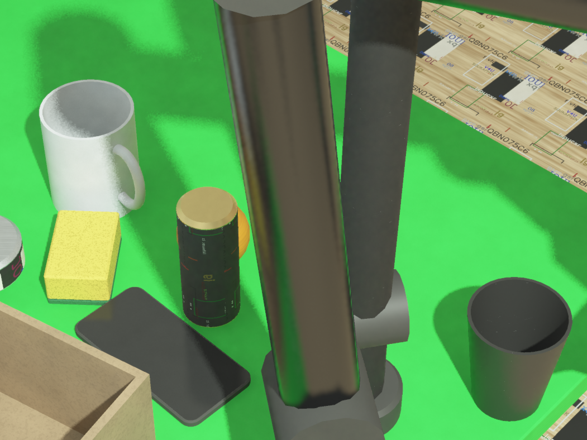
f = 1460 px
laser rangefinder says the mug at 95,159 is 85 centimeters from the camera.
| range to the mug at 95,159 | 85 centimeters |
